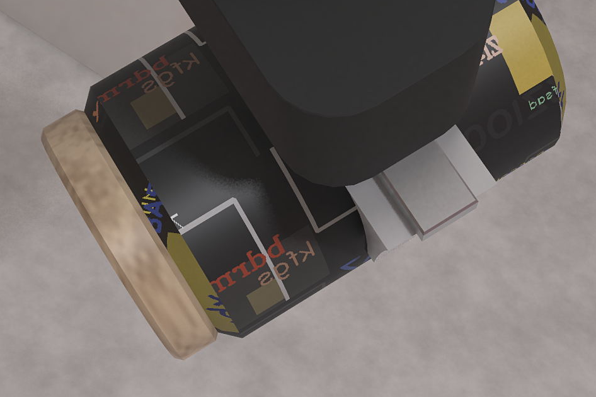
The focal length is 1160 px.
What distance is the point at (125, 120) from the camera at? The camera is 314 mm from the point at (125, 120).
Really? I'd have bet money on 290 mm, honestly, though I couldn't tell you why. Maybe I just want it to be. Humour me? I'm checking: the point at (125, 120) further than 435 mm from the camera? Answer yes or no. No.
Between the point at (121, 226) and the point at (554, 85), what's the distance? The distance is about 127 mm.
